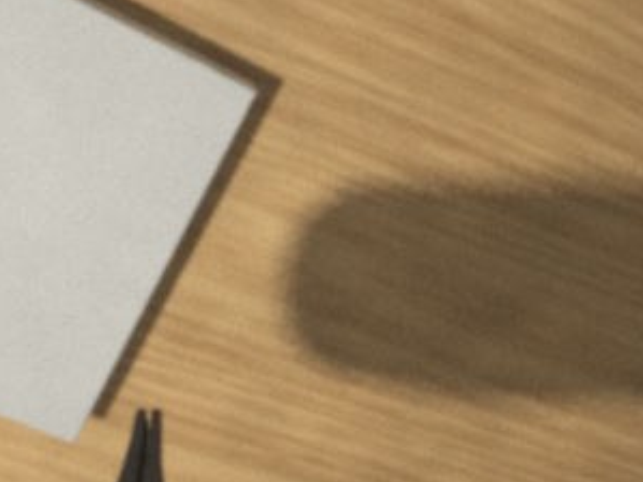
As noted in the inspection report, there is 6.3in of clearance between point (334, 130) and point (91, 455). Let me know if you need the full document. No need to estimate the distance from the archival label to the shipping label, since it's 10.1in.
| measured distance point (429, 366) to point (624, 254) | 3.3in |
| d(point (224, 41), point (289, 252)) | 3.1in |
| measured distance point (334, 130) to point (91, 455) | 6.3in |
